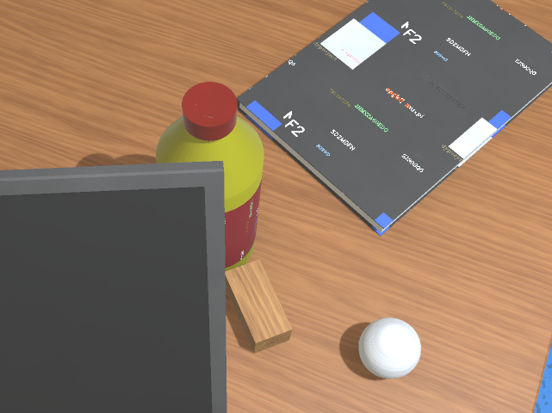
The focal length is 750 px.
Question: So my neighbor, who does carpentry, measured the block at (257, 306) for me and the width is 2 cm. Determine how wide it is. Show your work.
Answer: Real size = 2.0 cm (given)
So the width is 2.0 cm.
